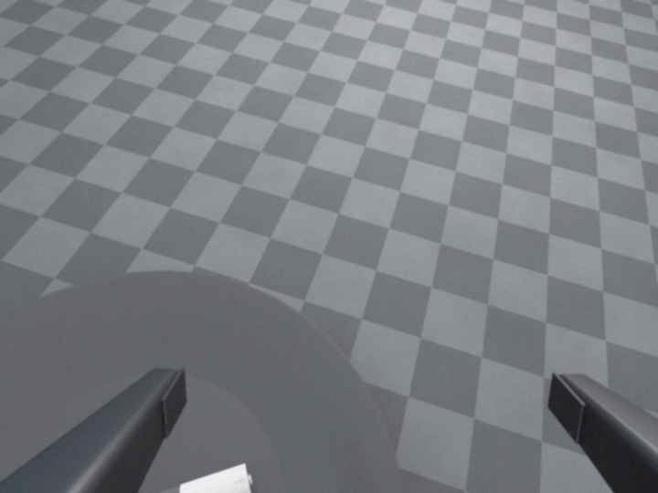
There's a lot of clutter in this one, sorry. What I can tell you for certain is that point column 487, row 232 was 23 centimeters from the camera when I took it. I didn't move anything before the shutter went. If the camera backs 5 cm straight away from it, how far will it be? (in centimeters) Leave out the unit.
28

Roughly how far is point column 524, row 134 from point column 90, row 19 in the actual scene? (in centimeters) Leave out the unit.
29.4

